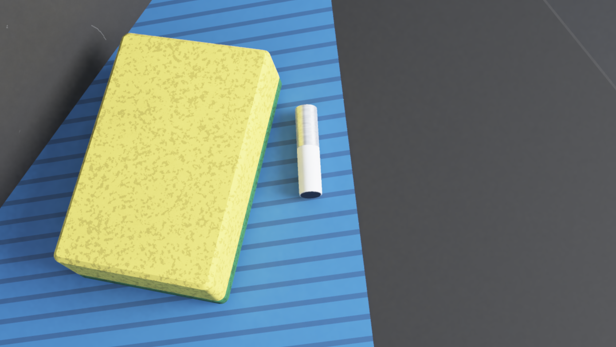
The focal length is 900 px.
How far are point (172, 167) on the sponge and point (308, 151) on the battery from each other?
6.3 centimetres
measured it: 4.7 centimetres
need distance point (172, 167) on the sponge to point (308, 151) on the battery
4.7 centimetres
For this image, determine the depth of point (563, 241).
29.3 centimetres
